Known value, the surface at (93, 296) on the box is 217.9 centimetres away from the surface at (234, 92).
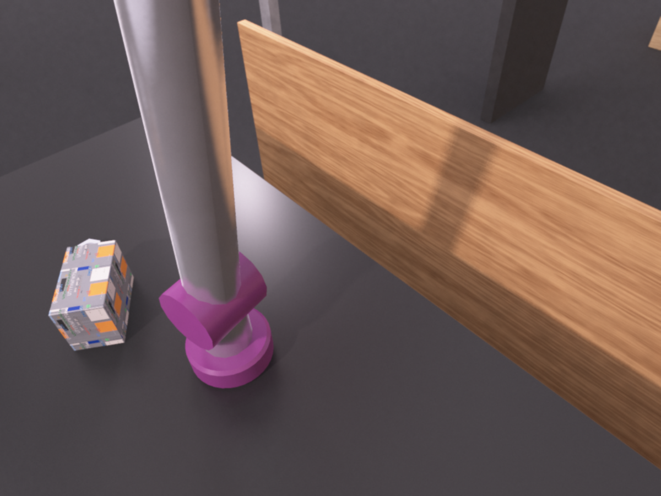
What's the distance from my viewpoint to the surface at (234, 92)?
around 258.7 centimetres
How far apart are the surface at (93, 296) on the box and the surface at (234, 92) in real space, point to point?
217.9 centimetres
